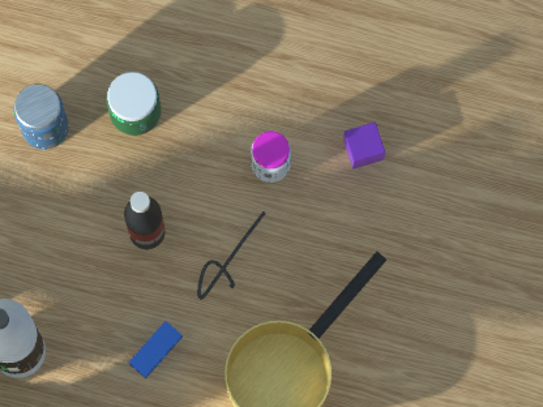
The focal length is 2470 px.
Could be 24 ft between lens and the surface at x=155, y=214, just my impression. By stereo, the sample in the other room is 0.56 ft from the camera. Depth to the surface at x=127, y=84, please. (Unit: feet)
Approximately 13.2 ft
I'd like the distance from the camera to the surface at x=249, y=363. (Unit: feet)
Approximately 13.2 ft
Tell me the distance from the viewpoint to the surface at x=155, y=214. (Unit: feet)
Approximately 12.8 ft
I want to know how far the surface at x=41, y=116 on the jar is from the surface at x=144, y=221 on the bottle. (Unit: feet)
Approximately 0.8 ft
